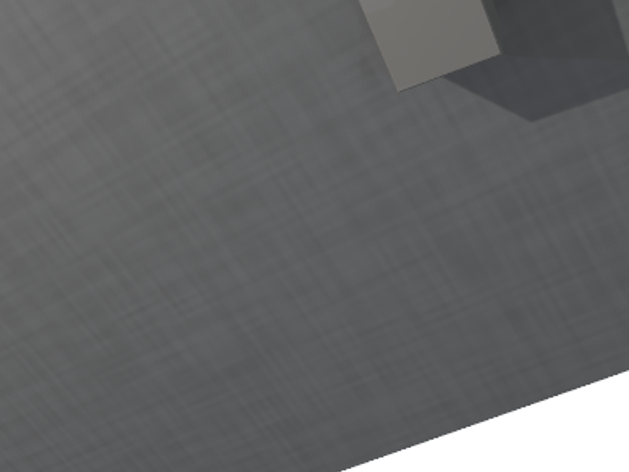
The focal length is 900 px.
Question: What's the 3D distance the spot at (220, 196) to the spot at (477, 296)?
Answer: approximately 11 cm

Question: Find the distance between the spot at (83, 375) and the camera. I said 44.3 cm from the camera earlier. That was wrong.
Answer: approximately 41.5 cm

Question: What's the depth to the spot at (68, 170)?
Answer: approximately 36.3 cm

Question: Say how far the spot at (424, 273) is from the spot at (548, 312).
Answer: approximately 5.2 cm

